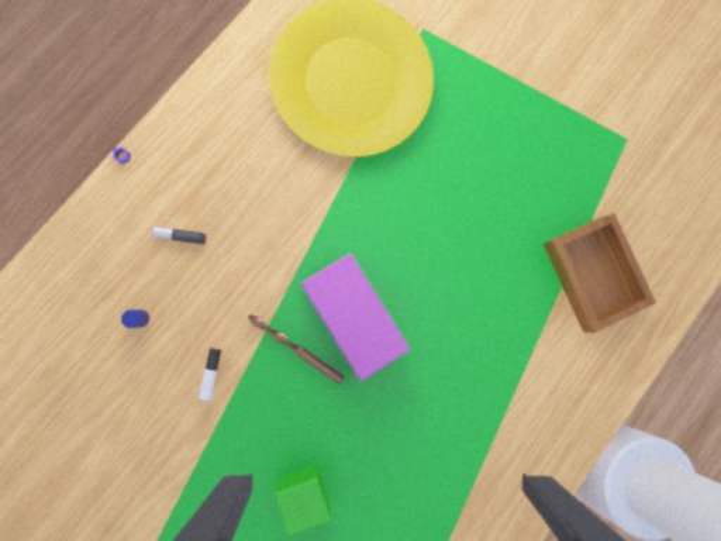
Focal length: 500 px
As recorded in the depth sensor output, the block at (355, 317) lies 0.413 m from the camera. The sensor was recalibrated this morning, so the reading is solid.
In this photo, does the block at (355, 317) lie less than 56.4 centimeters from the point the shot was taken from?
yep
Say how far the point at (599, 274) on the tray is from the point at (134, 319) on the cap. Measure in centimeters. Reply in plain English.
As the crow flies, the point at (599, 274) on the tray to the point at (134, 319) on the cap is 42.1 centimeters.
